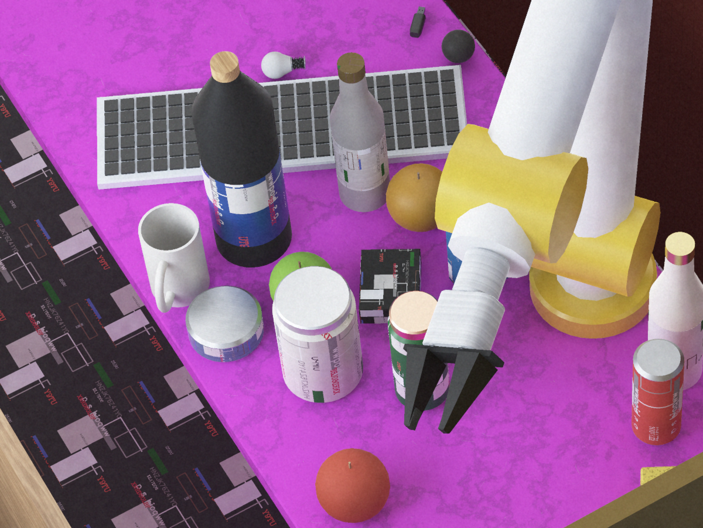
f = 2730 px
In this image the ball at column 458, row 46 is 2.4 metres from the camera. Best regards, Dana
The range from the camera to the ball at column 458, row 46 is 2.4 metres.
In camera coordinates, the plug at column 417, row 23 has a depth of 2.44 metres.
